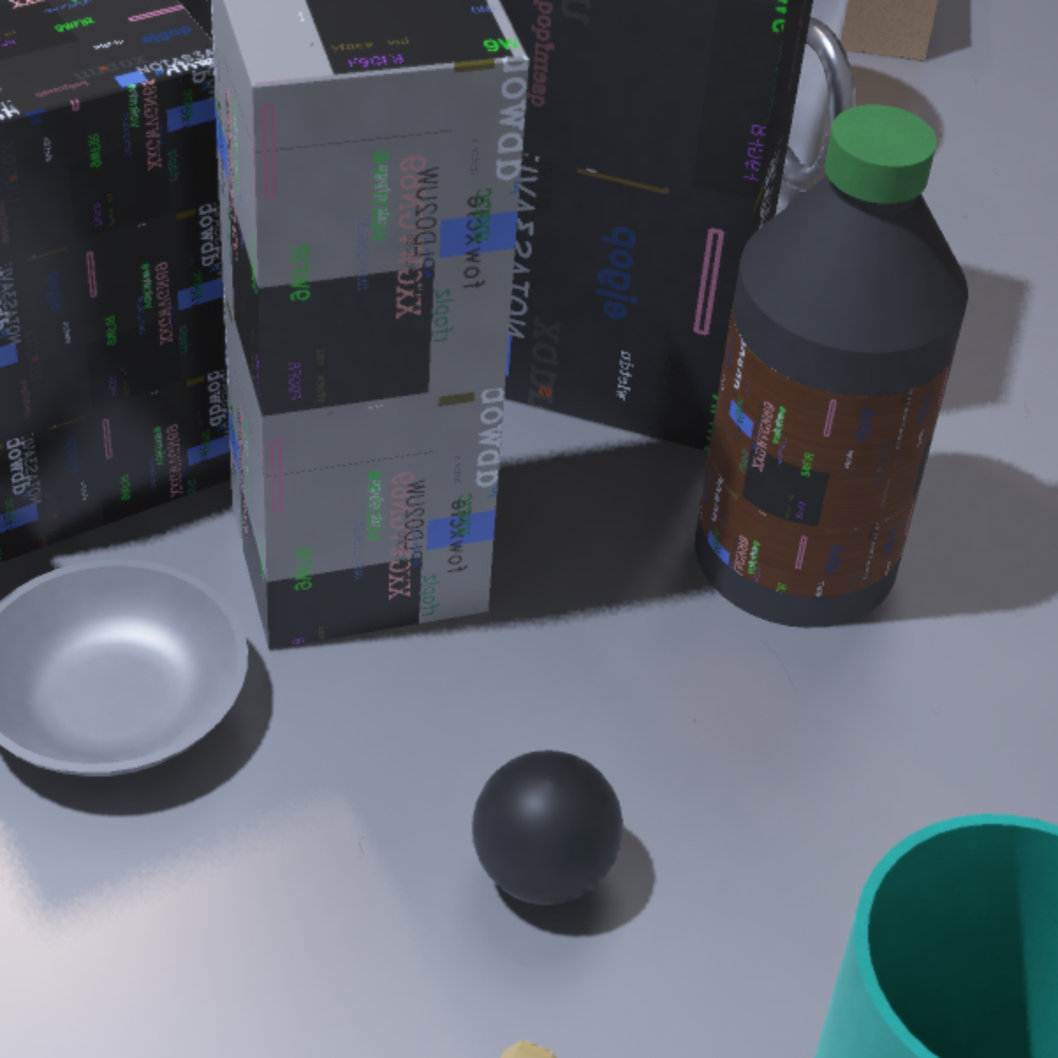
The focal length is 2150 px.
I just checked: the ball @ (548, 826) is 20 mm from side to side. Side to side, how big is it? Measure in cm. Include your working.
Physical size = 2.0 cm (given)
Answer: 2.0 cm
